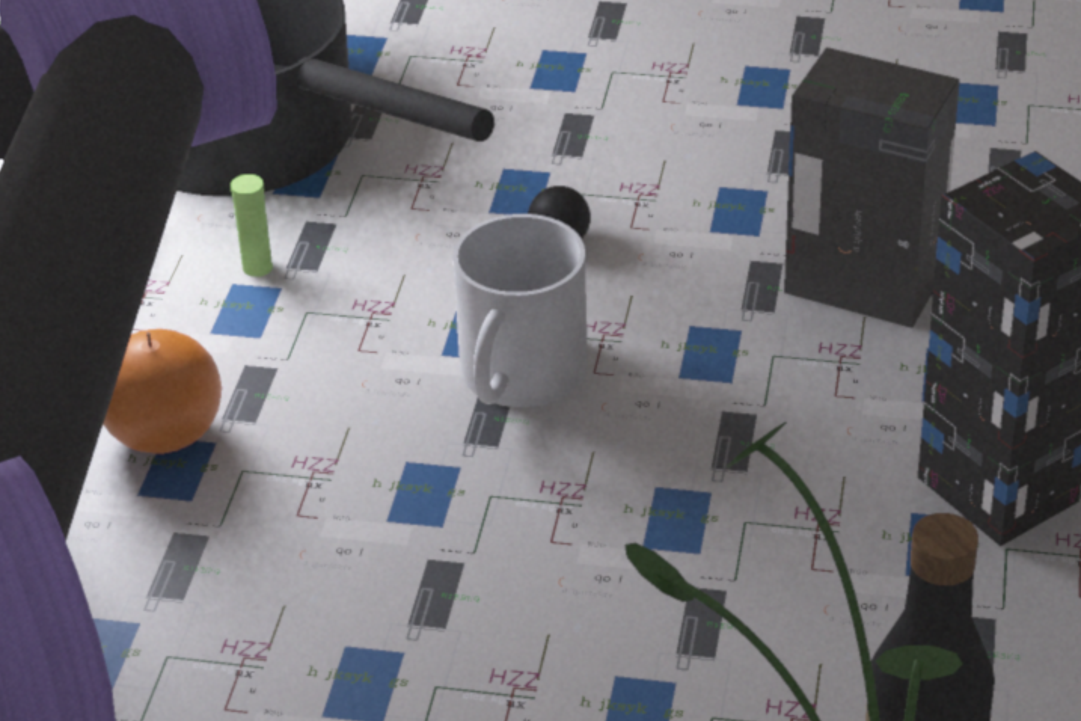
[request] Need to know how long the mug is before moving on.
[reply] ~0.12 metres.
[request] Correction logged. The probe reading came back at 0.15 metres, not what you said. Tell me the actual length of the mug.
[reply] 0.15 metres.
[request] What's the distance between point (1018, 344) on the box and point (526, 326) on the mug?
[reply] ~0.39 metres.
